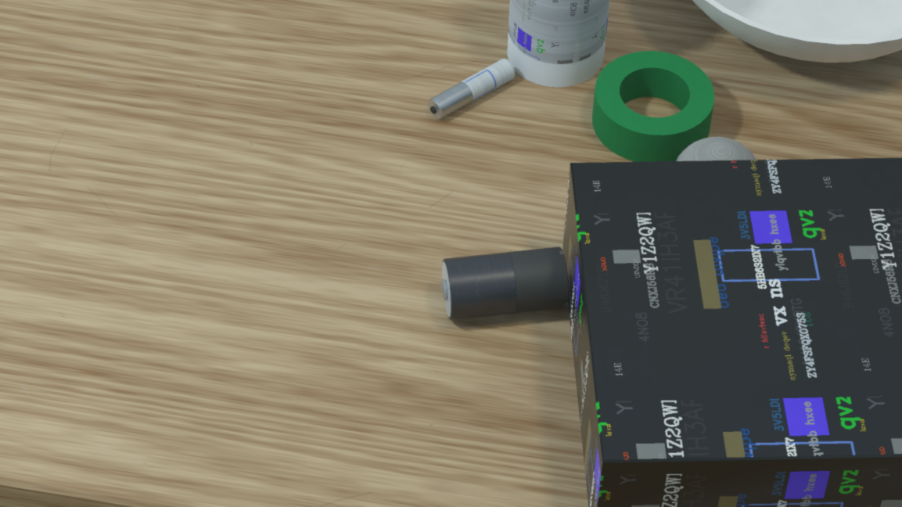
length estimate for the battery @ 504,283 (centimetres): 5.2
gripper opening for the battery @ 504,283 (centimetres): 2.5
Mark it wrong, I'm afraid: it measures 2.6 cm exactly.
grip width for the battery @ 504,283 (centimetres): 2.6
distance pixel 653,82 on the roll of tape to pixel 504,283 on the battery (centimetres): 15.8
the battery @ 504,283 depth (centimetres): 96
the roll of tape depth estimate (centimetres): 106.4
